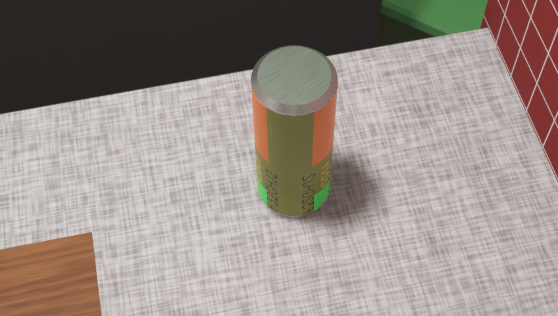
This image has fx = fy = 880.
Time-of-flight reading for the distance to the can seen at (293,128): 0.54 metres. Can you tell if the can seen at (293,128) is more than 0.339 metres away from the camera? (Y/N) Y
